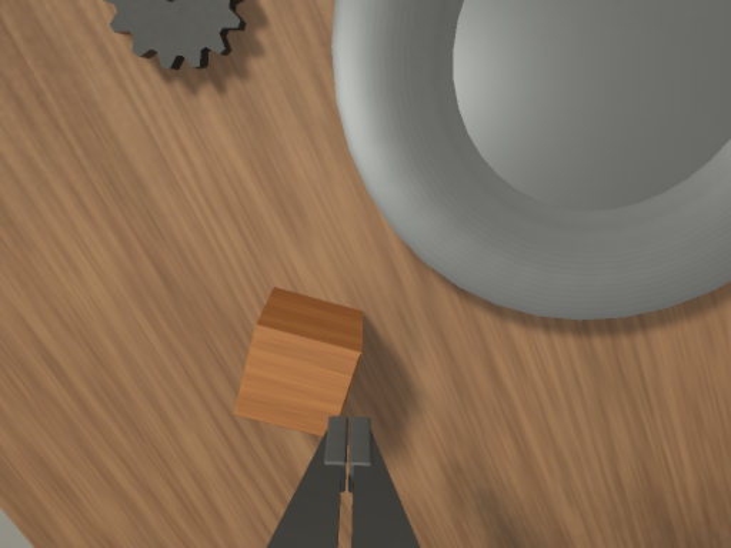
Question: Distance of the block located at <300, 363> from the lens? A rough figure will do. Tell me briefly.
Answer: Maybe 20 cm.

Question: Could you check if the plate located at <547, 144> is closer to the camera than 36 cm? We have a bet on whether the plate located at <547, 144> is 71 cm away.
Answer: Yes

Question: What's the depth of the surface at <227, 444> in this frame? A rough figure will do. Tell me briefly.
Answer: Looks like 26 cm.

